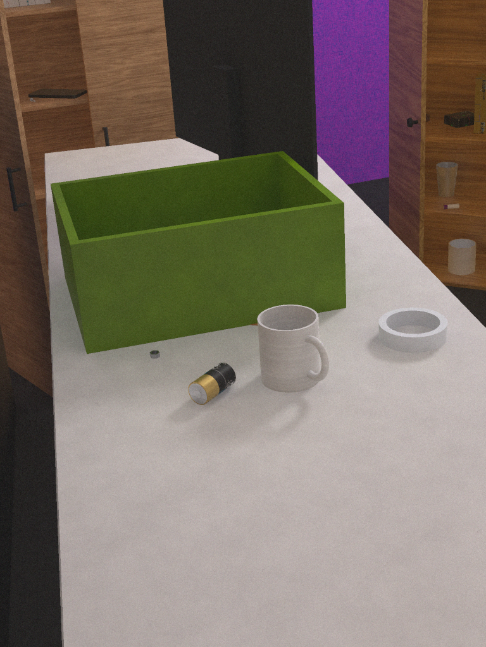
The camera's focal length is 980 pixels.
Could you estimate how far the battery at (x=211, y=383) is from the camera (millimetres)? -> 1268
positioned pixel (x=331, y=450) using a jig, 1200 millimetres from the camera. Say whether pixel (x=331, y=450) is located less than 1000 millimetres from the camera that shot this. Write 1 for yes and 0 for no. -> 0
